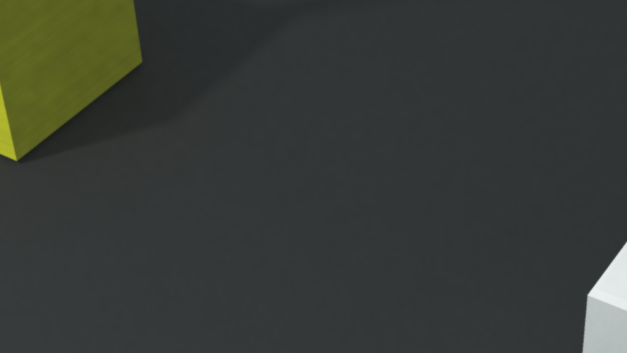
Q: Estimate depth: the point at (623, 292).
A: 46.8 centimeters
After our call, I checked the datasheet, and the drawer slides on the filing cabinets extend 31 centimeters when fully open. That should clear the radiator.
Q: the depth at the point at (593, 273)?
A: 54.9 centimeters
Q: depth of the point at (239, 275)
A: 55.7 centimeters
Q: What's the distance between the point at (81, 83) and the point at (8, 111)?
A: 4.2 centimeters
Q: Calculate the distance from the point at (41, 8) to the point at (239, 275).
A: 13.3 centimeters
